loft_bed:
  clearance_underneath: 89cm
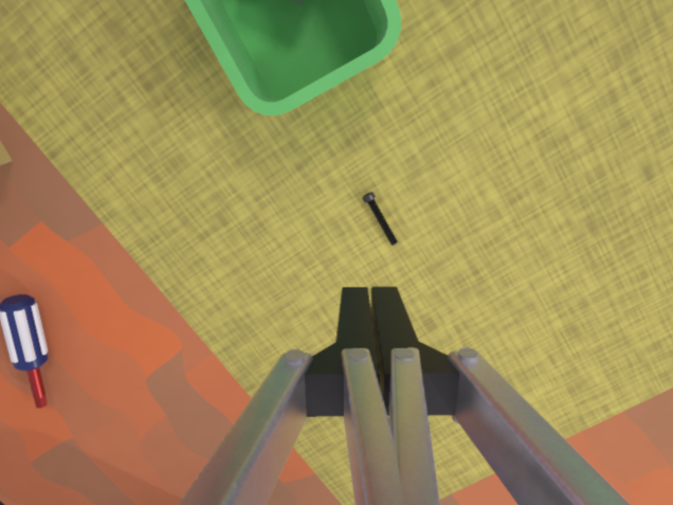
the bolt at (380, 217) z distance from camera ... 34.1cm.
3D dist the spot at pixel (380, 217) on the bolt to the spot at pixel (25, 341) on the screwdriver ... 28.1cm.
